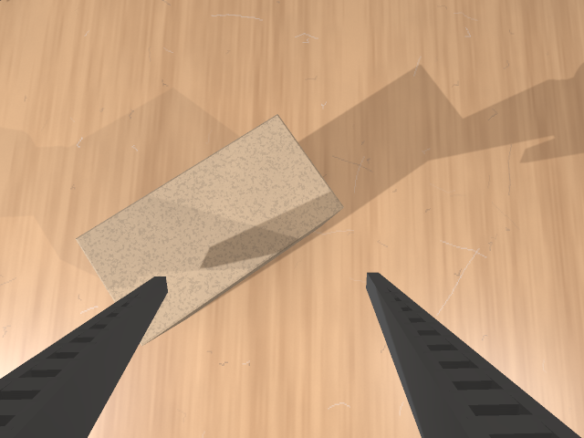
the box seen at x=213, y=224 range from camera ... 14 centimeters
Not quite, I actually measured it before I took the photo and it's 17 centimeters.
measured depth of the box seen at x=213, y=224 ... 17 centimeters
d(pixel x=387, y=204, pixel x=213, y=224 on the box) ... 15 centimeters
